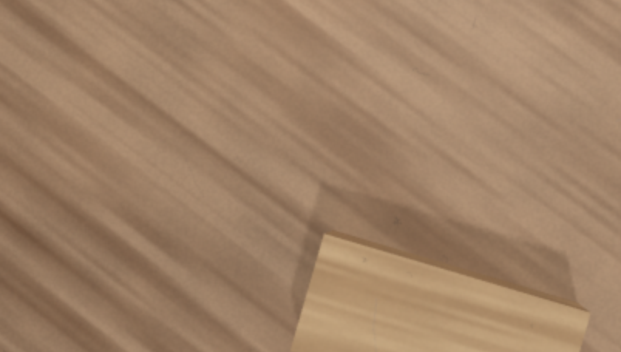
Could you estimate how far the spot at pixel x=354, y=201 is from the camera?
192 mm
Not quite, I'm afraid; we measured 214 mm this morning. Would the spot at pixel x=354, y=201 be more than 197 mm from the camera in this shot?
yes
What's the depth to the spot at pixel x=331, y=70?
216 mm
